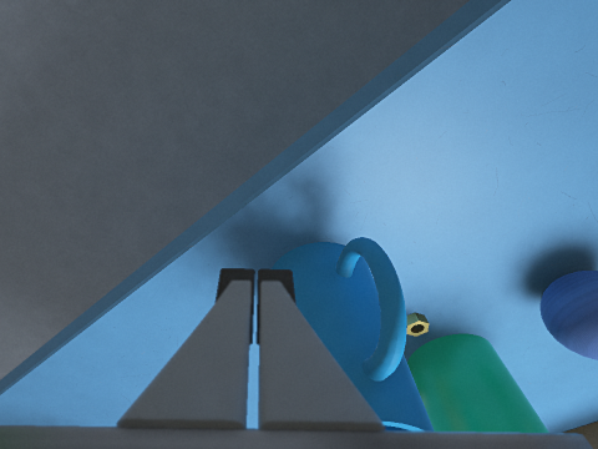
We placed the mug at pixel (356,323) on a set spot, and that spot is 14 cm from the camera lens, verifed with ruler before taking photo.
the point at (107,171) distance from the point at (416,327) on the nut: 87 cm
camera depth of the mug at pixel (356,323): 14 cm
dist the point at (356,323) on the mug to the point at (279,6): 74 cm
